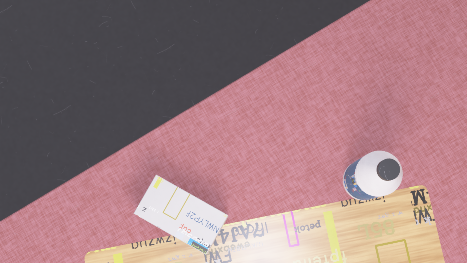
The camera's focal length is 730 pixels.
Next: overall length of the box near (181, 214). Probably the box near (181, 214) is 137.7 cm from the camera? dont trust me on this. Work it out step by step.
Depth ~ 112.6 cm
Edge pixels: (145, 193), (217, 235)
Size in pixels = sqrt((217 - 145)**2 + (235 - 193)**2) = 83 px
True size = depth * size in pixels / focal length = 112.6 * 83 / 730 = 12.8 cm
